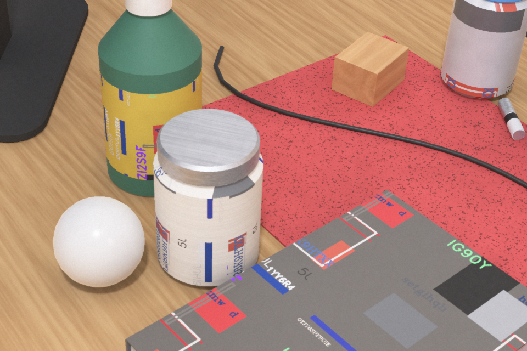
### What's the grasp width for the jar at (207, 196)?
2.6 in.

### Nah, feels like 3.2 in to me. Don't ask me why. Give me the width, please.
2.6 in.

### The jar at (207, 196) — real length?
4.4 in.

